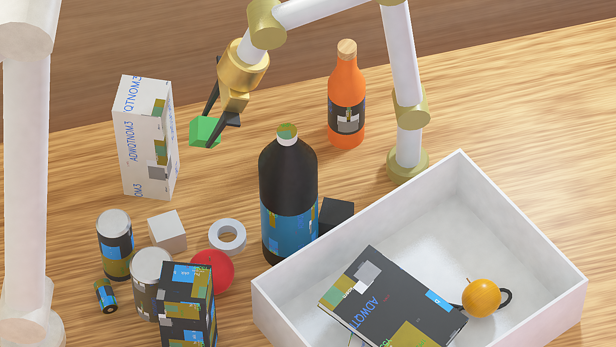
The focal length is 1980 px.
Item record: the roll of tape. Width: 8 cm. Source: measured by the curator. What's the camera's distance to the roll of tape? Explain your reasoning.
Real size = 8.0 cm (given)
Edge pixels: (208, 237), (246, 237)
Size in the image = 246 - 208 = 38 px
Depth = focal length · real size / size in the image = 1980 · 8.0 / 38 = 416.8 cm
